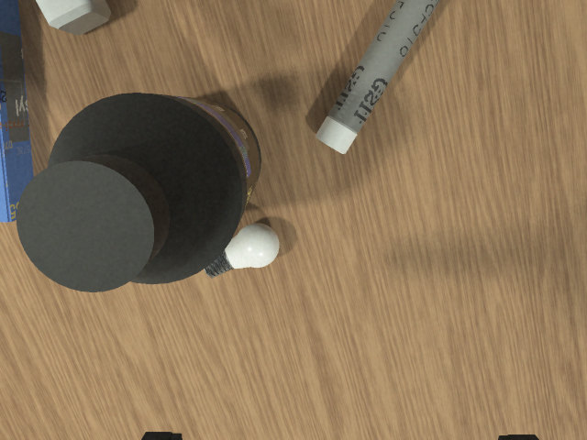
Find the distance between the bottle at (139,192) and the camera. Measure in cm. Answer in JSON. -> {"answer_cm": 9.4}
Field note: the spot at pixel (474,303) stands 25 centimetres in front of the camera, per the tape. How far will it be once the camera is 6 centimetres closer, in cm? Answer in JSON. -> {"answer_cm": 19}
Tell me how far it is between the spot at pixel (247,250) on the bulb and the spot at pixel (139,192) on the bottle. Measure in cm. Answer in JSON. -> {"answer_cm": 12.4}
